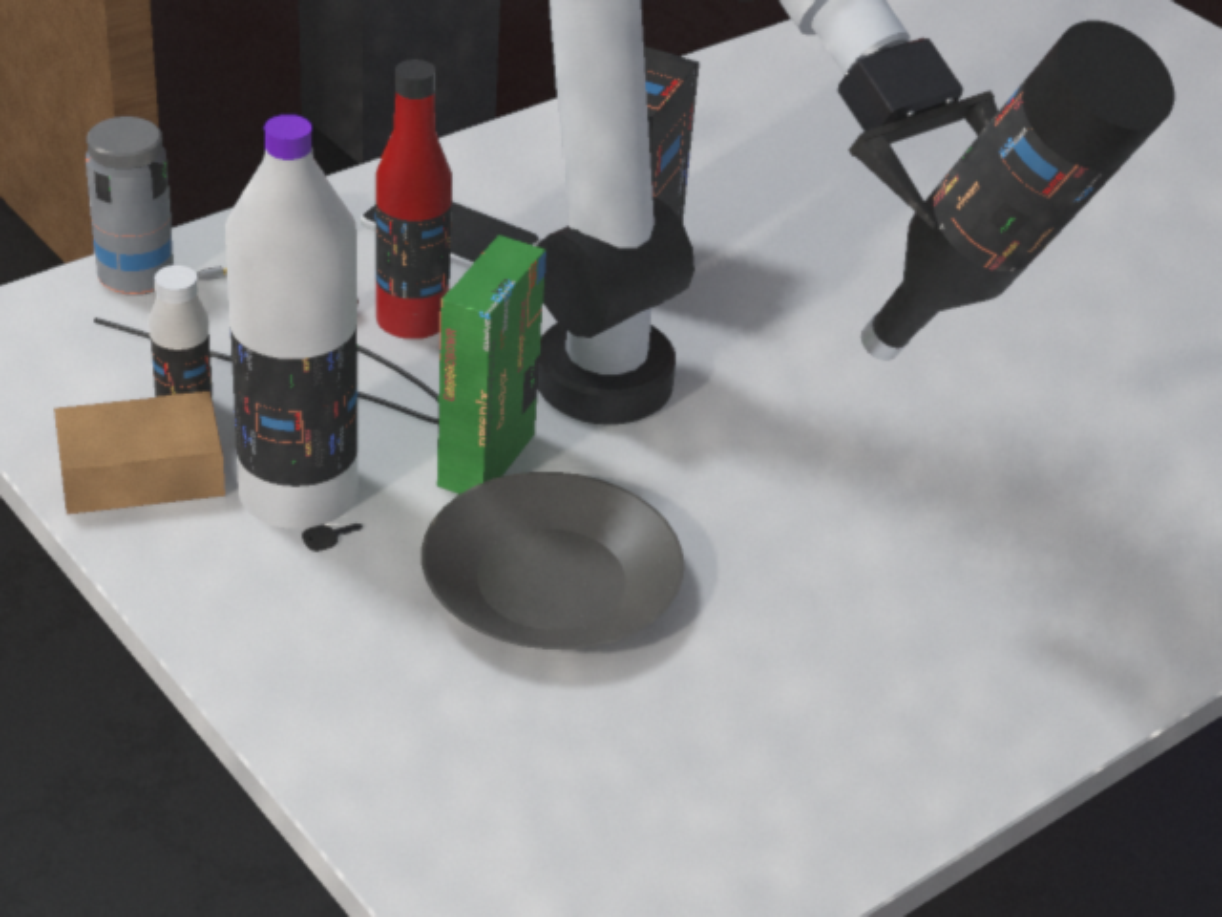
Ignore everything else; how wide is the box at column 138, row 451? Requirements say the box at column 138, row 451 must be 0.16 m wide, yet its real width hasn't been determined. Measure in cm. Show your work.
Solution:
Depth ≈ 160.5 cm
Edge pixels: (59, 461), (219, 442)
Apparent span = √((219 − 59)² + (461 − 442)²) = 161 px
Focal length ≈ 2230 px
Physical span = depth × apparent span / focal length = 160.5 × 161 / 2230 = 11.6 cm
